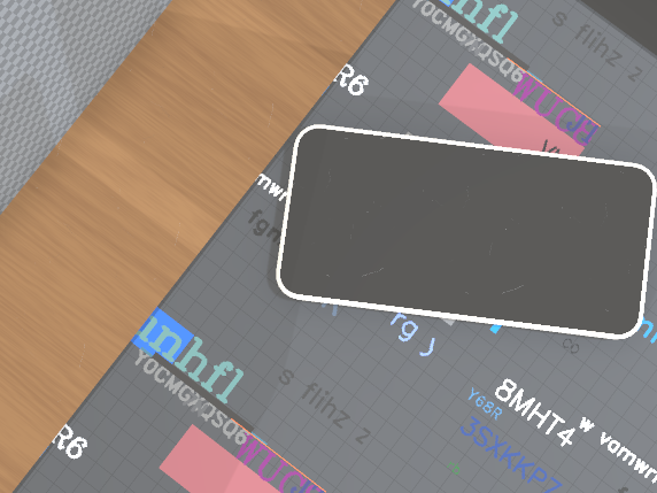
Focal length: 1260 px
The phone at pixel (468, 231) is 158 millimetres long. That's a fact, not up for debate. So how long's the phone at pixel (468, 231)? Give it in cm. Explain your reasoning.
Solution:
True size = 15.8 cm (given)
Answer: 15.8 cm
